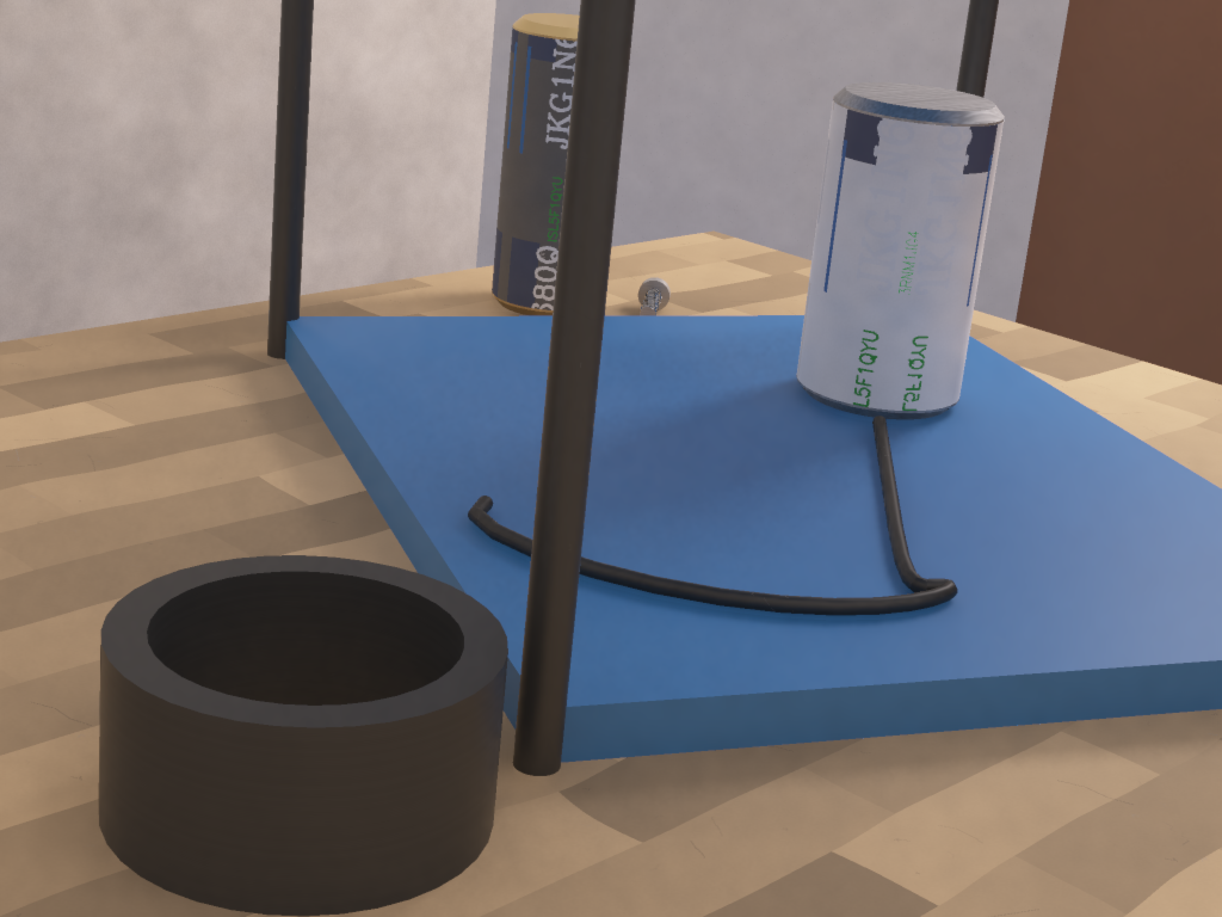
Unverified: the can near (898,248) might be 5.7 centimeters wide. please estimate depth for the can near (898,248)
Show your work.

True size ≈ 6.4 cm
Endpoints: (815, 239), (980, 263)
Apparent size = √((980 - 815)² + (263 - 239)²) = 167 px
Focal length ≈ 2040 px
Distance = focal length · true size / apparent size = 2040 · 6.4 / 167 = 78.2 cm
